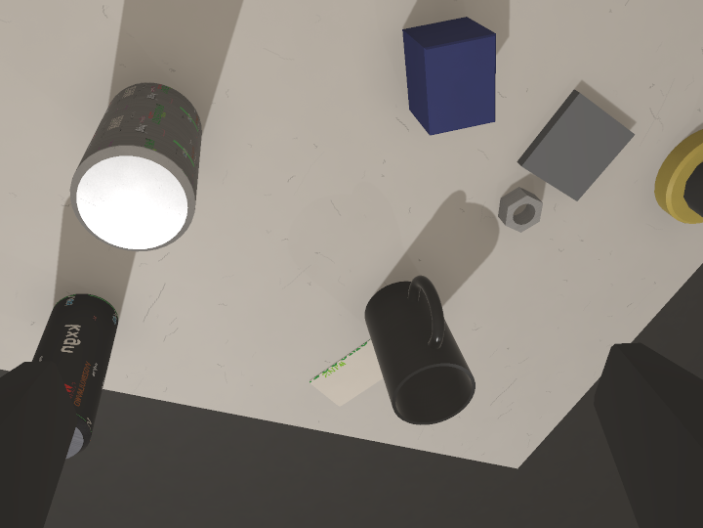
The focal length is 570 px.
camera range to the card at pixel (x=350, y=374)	59.1cm
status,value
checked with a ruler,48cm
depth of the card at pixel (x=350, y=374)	48cm
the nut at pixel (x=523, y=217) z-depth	41.6cm
